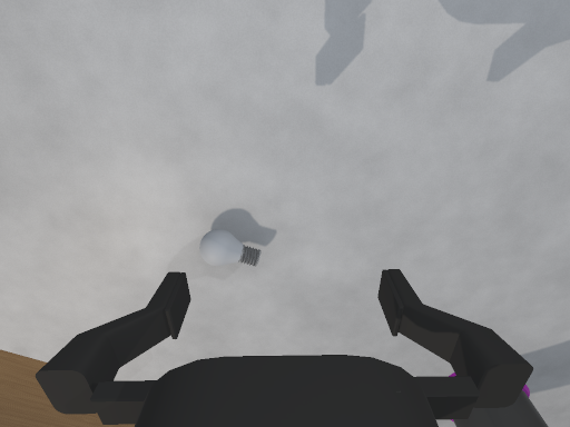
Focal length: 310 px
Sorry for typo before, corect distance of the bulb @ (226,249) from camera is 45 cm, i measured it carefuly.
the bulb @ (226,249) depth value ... 45 cm.
